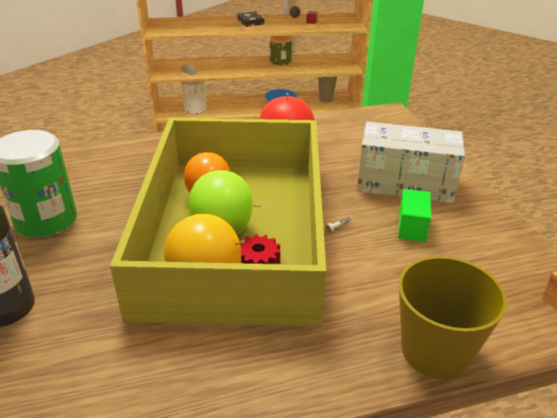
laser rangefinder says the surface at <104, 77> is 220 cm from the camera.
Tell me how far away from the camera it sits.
220 cm

